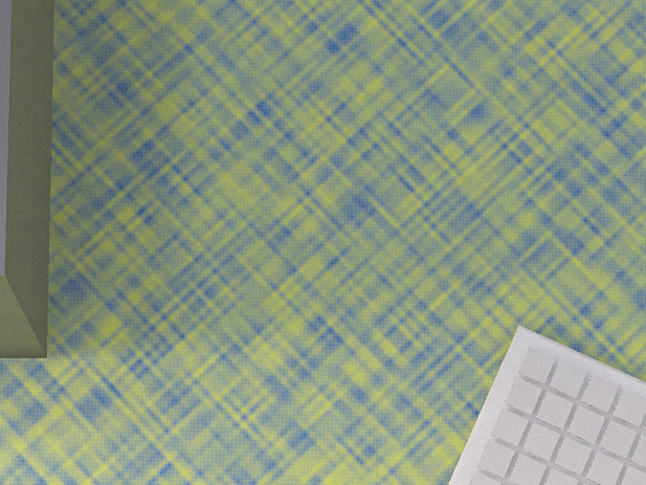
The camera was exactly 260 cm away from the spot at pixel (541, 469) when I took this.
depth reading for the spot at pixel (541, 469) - 260 cm
